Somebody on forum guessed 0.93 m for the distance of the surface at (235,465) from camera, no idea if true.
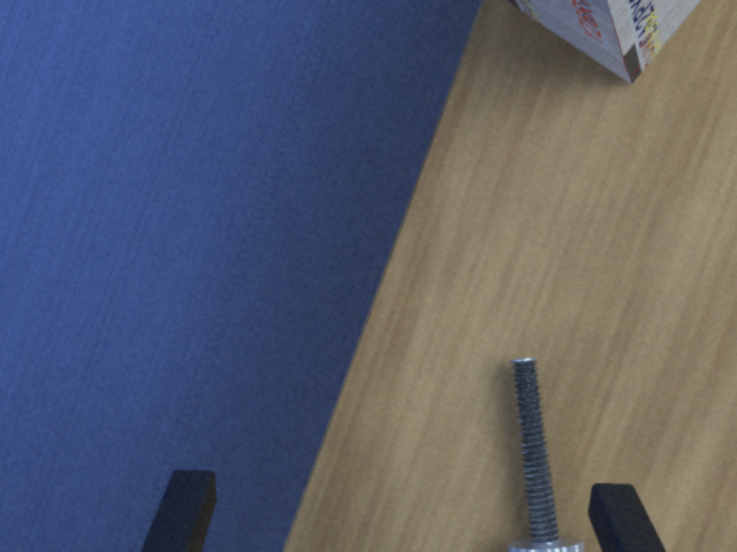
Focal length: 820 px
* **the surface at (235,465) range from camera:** 0.74 m.
